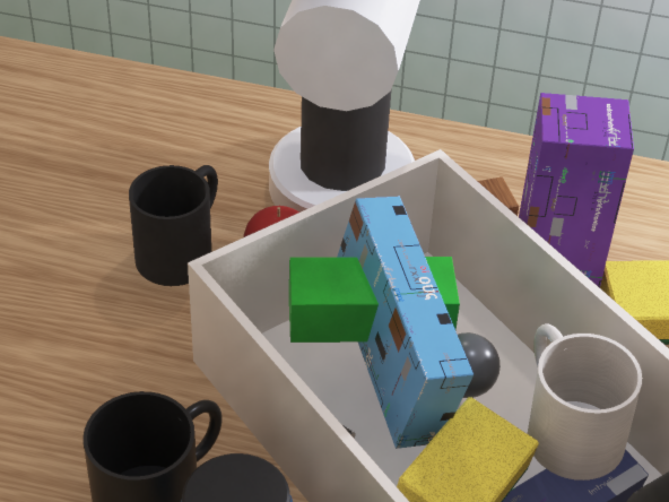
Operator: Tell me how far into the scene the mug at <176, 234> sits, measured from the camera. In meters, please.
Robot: Its depth is about 1.188 meters.
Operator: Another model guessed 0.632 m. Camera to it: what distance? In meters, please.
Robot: Looks like 1.188 meters.
